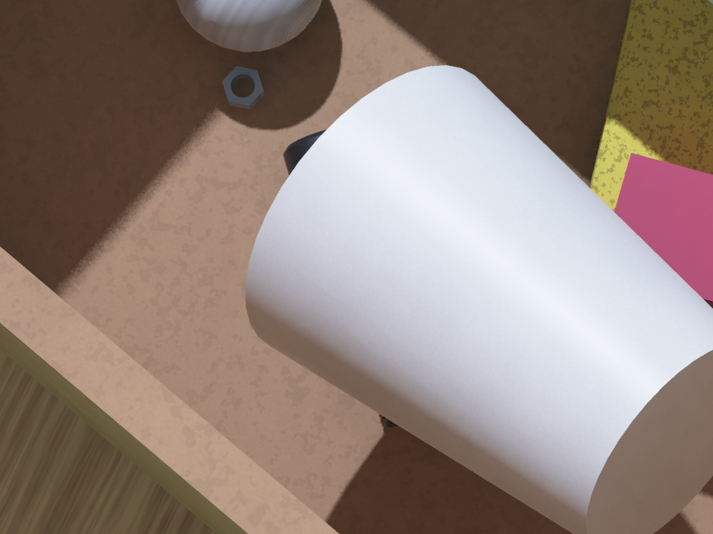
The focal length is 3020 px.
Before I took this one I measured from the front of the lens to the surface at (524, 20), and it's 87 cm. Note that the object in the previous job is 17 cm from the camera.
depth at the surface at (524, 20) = 87 cm
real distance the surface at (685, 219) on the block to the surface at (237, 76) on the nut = 15 cm
